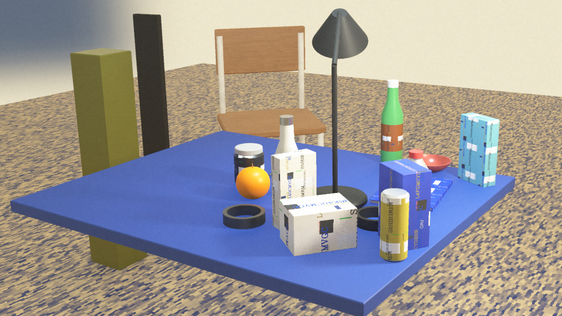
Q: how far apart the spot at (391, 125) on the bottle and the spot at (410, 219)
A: roughly 0.58 metres
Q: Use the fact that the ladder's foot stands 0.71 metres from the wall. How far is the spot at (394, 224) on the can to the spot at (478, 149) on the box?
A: roughly 0.53 metres
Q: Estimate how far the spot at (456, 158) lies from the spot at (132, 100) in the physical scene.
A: roughly 2.17 metres
